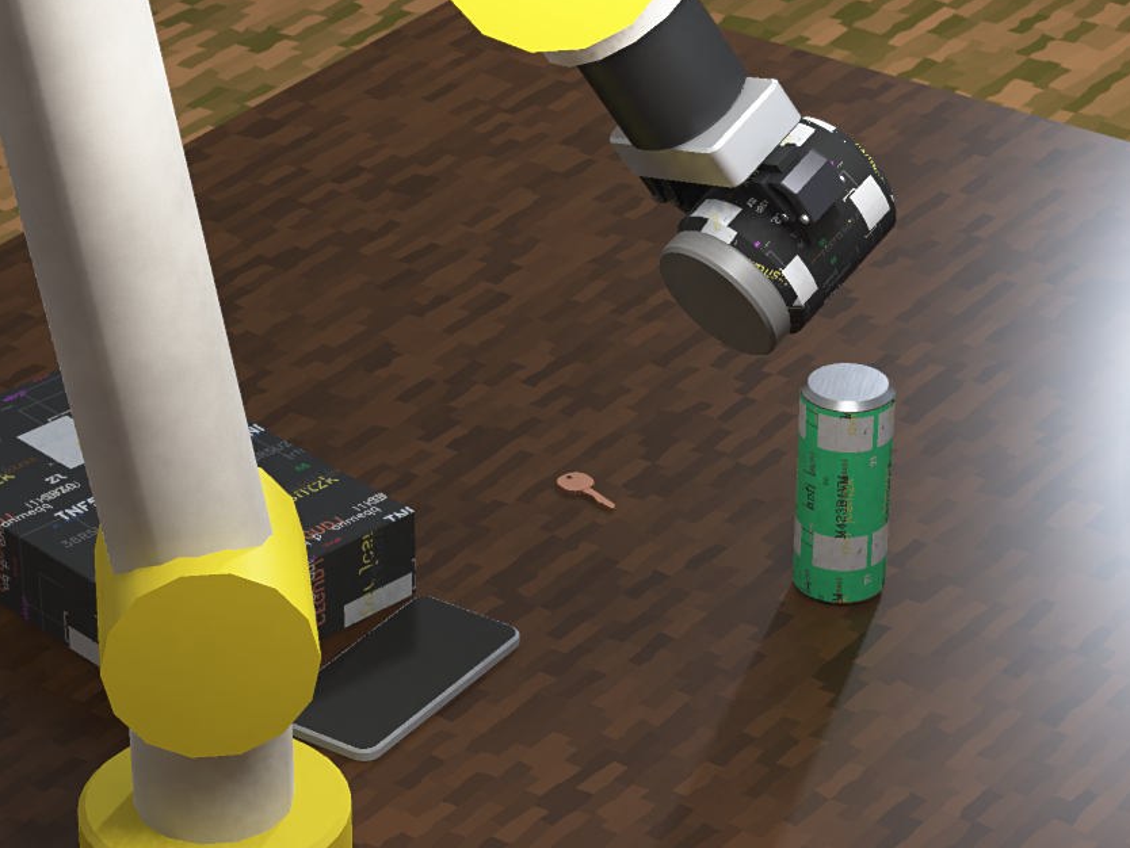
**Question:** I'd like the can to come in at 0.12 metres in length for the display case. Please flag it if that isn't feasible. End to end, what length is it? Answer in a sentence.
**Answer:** I make the can about 0.14 metres.

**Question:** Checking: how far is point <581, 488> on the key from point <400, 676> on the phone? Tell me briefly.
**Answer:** 0.24 metres or so.

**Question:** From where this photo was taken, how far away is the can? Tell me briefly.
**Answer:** Around 2.25 metres.

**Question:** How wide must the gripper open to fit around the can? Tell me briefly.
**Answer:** 0.05 metres

